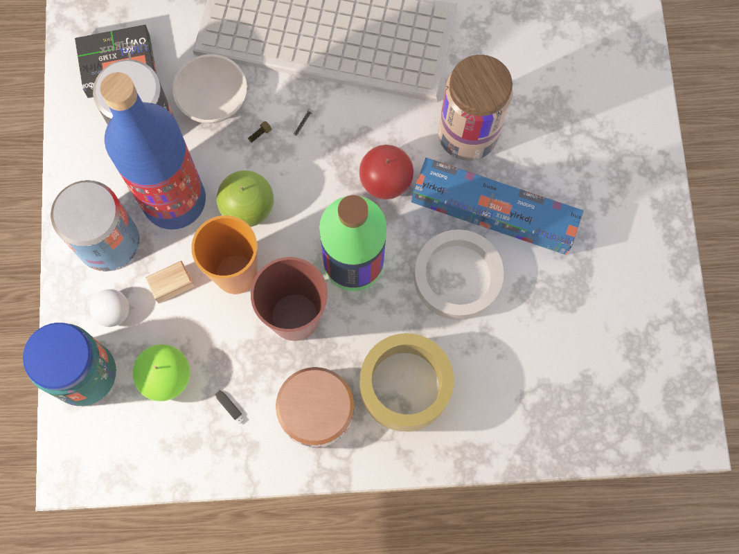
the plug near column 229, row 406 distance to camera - 1.155 m.
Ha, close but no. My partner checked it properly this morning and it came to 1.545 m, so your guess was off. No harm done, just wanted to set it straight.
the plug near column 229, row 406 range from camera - 1.545 m.
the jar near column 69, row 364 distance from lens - 1.415 m.
